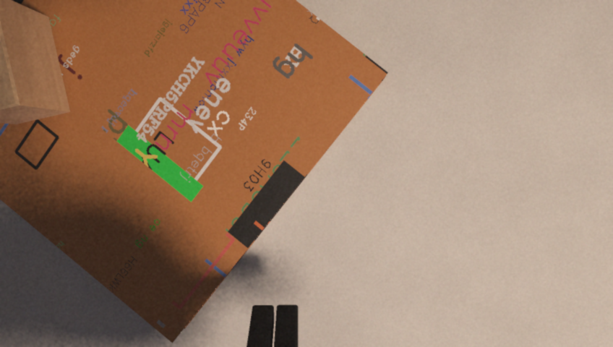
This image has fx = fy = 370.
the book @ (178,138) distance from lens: 16 centimeters
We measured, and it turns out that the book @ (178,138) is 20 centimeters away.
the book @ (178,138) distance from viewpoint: 20 centimeters
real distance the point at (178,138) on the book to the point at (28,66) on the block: 8 centimeters
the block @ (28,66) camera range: 18 centimeters
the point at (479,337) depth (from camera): 21 centimeters
